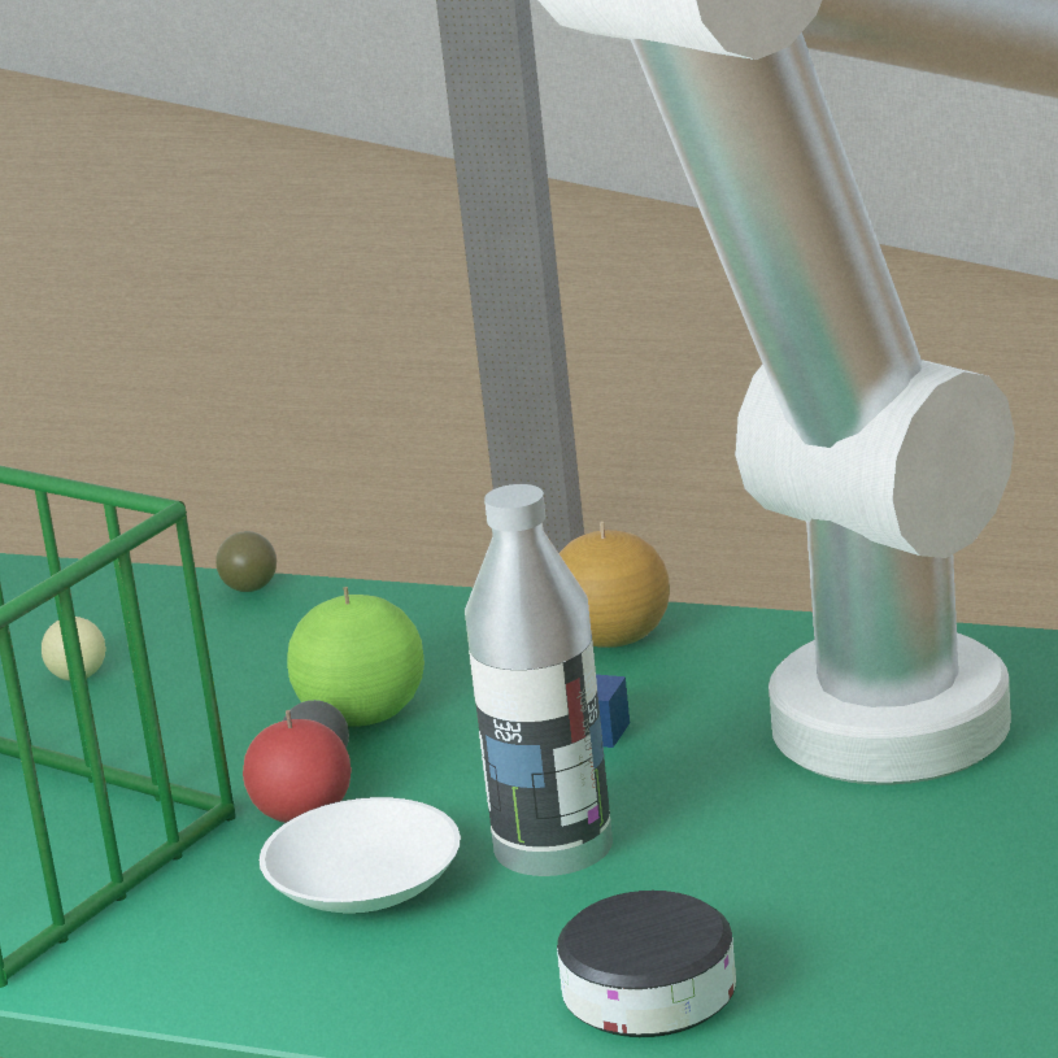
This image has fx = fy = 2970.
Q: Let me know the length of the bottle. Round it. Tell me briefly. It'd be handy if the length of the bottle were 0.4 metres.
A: Along its longest axis, the bottle measures 0.2 metres.
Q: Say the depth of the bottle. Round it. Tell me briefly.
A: Relative to the camera, the bottle sits at a depth of 1.5 metres.
